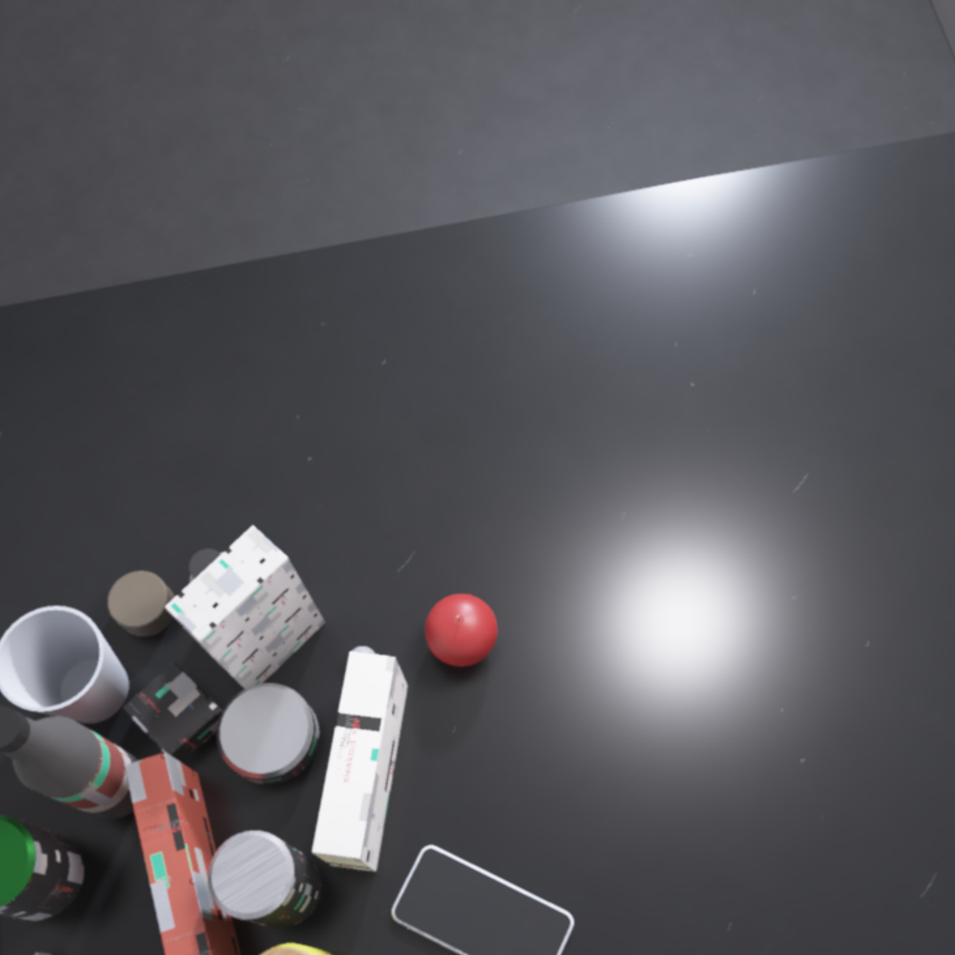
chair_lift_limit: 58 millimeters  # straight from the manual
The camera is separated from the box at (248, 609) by 932 millimeters.
